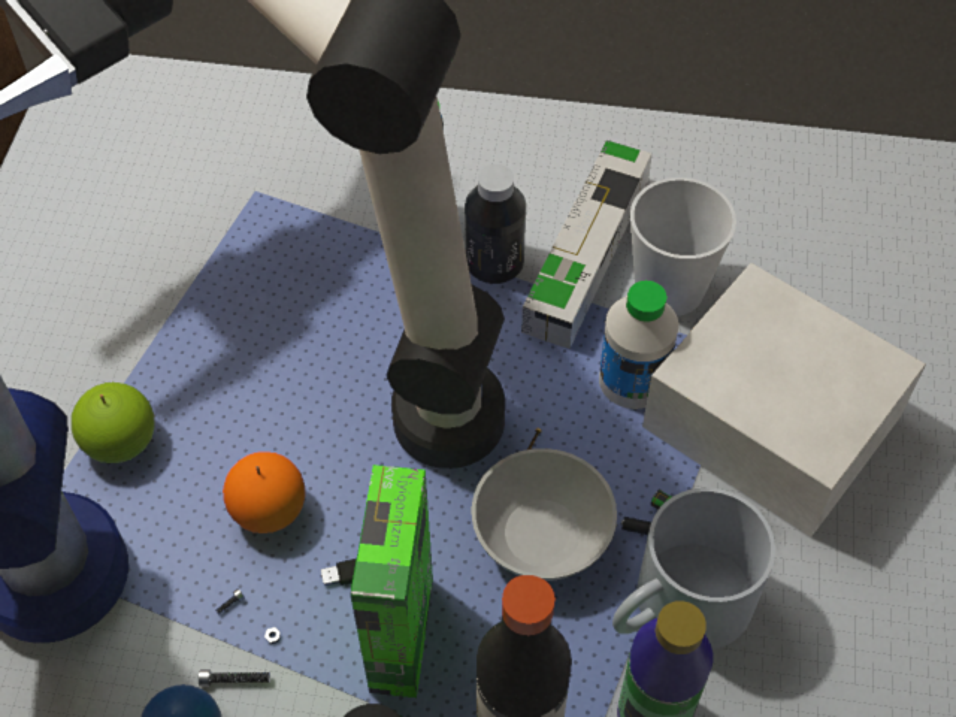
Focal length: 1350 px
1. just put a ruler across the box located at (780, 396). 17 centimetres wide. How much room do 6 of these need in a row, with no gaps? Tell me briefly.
It works out to 102 centimetres.
